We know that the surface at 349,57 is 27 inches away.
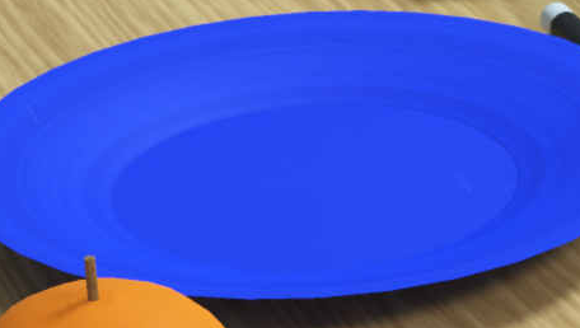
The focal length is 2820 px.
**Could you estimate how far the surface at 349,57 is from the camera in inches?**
27

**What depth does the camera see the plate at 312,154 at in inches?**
25.5

